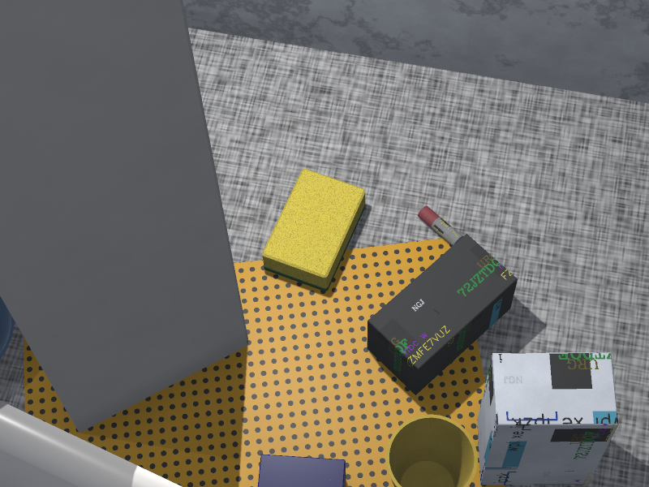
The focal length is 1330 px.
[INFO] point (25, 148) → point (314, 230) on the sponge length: 0.5 meters
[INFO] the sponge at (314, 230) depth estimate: 1.31 meters
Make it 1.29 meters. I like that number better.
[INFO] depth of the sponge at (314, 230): 1.31 meters
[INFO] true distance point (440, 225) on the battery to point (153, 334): 0.33 meters
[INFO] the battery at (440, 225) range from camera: 1.33 meters
